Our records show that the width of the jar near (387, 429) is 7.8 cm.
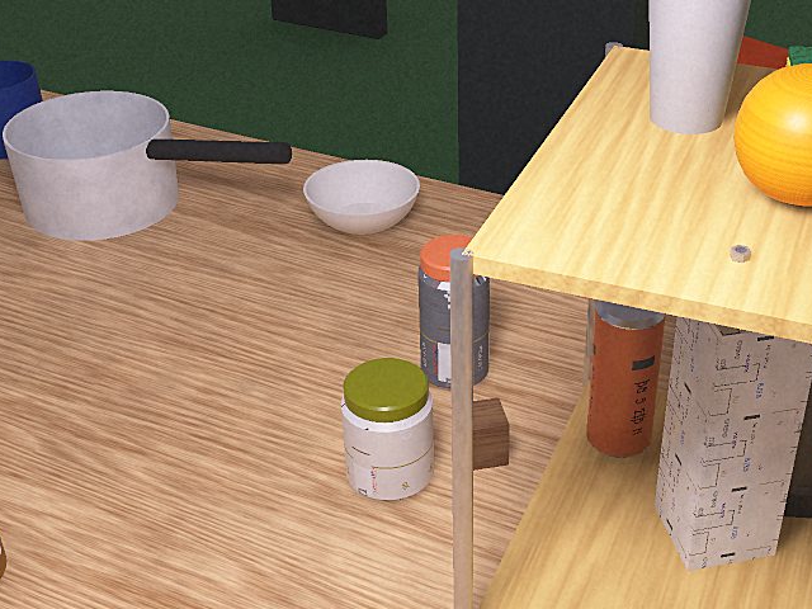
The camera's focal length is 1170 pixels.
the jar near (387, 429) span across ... 7.8 cm
